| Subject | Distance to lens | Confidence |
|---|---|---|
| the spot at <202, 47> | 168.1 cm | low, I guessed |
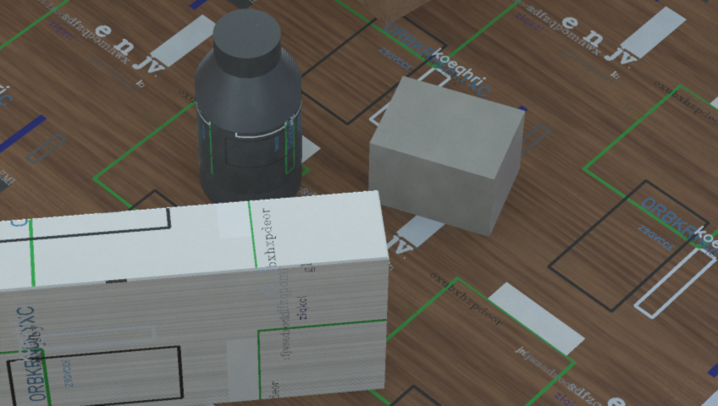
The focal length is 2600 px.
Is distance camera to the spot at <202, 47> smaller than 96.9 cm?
No
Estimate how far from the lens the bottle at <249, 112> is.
115.1 cm
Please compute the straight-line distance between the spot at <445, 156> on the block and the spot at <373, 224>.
10.3 cm
